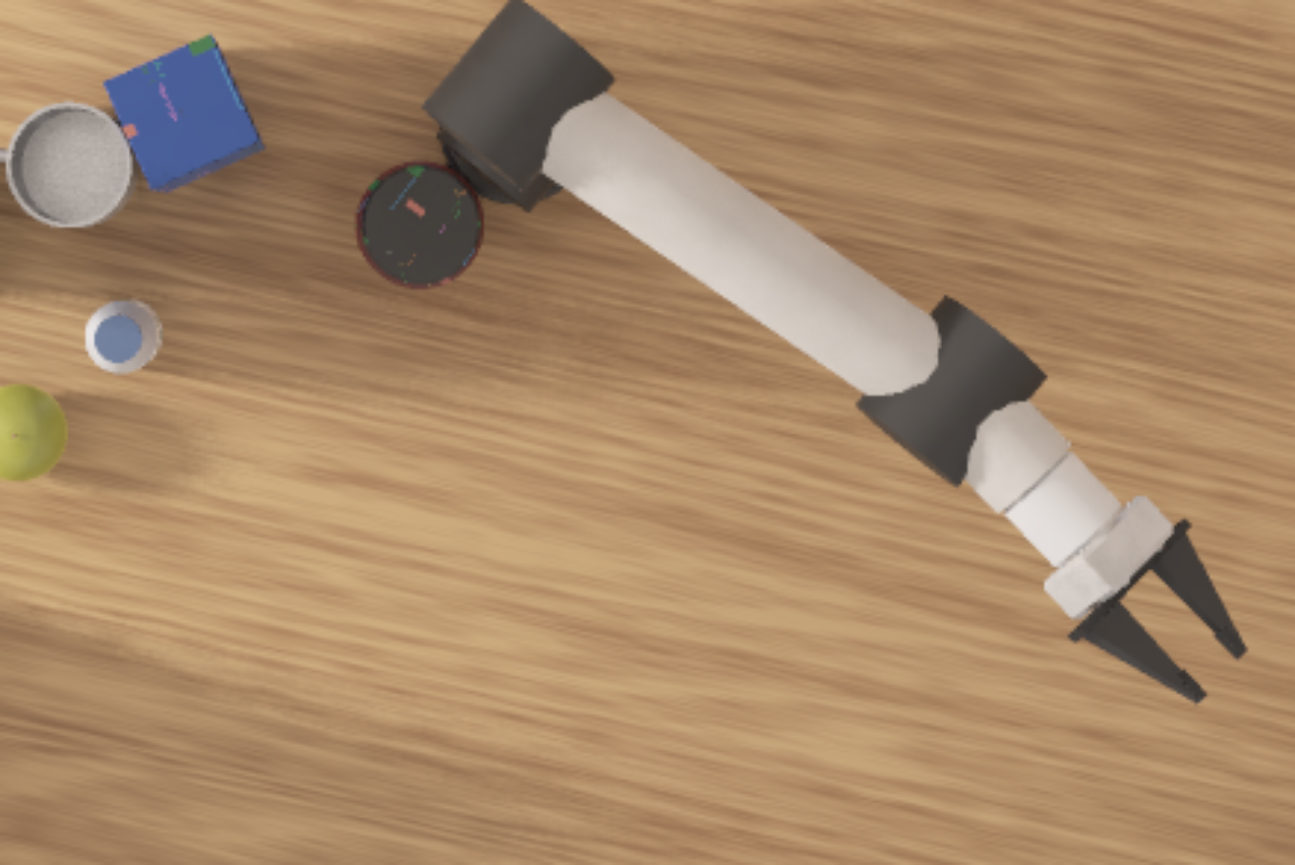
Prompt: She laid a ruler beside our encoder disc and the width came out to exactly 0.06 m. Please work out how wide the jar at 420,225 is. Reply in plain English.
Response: Edge to edge, the jar at 420,225 spans 0.08 m.

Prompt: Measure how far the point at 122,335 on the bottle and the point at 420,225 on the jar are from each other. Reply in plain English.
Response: From the point at 122,335 on the bottle to the point at 420,225 on the jar it is 0.2 m.

